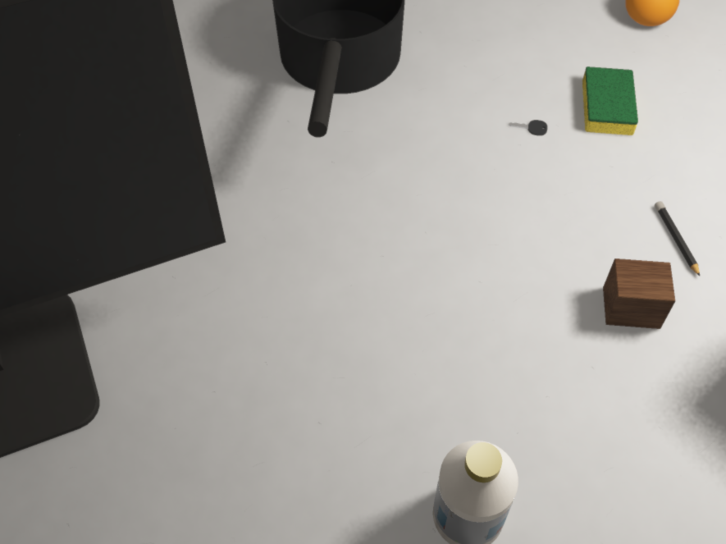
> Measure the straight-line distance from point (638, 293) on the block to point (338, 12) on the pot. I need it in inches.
23.5 inches
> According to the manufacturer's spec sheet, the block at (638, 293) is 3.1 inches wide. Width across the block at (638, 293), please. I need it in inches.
3.1 inches
